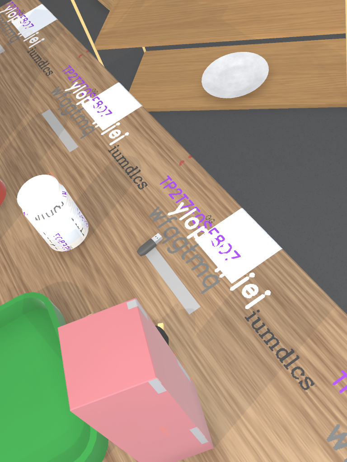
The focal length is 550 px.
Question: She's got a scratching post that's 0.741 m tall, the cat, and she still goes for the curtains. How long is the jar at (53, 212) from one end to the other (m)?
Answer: 0.107

